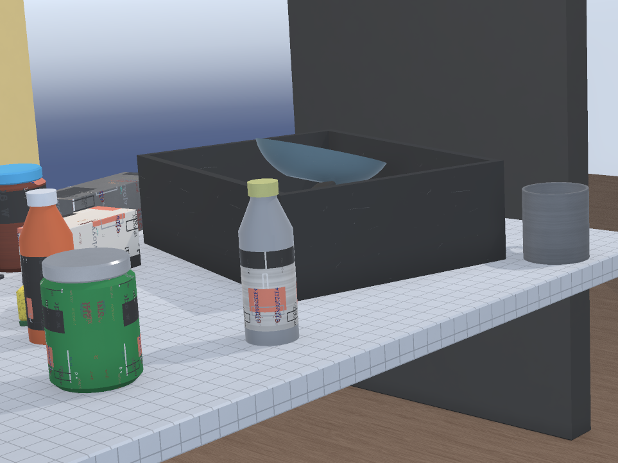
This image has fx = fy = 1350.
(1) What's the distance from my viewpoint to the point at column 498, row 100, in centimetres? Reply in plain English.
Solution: It's about 310.4cm away.
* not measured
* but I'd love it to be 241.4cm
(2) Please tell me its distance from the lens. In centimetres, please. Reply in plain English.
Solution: That's 310.4cm.
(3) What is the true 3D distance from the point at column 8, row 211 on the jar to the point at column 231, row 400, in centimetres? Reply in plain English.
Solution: About 60.7cm apart.
